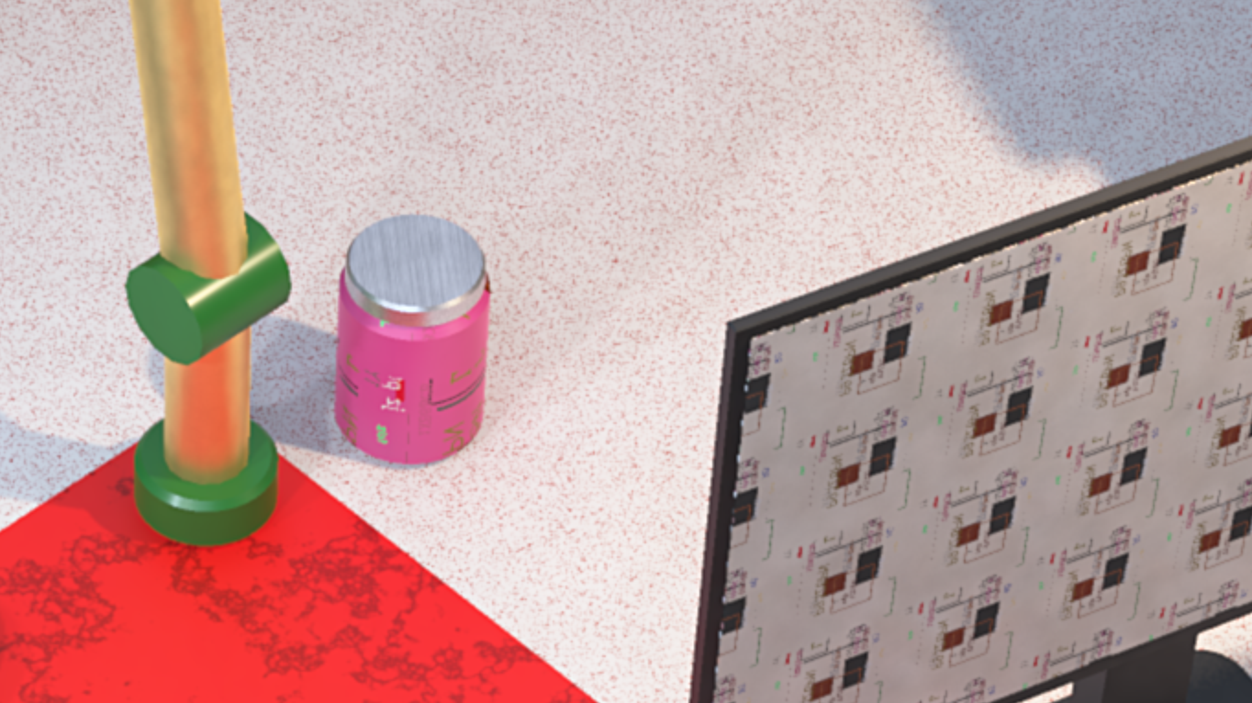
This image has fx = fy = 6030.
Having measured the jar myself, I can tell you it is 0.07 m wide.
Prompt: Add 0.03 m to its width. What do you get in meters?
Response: 0.1

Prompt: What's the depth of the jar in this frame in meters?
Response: 2.79

